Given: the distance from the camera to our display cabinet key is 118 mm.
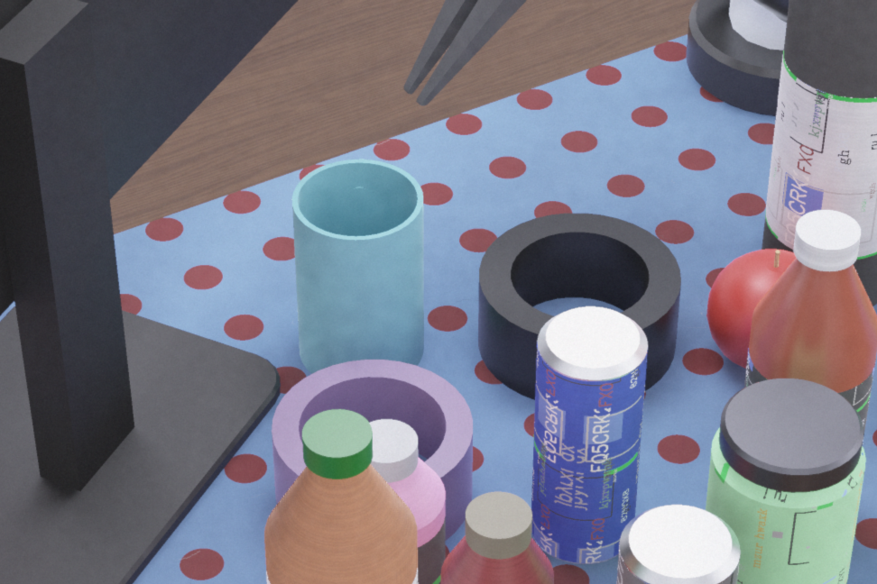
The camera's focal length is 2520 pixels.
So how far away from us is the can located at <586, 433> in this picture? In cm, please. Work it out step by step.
Actual size ≈ 5.2 cm
Endpoints: (534, 433), (641, 437)
Apparent size = √((641 − 534)² + (437 − 433)²) = 107 px
Distance from the camera = focal length × actual size ÷ apparent size = 2520 × 5.2 ÷ 107 = 122.5 cm
